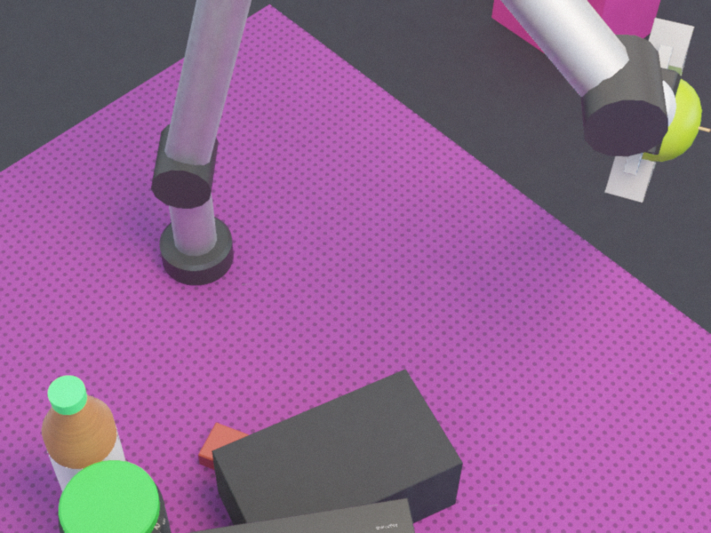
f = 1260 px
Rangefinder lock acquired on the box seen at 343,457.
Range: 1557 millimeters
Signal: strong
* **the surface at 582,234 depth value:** 3393 millimeters
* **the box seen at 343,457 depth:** 1557 millimeters
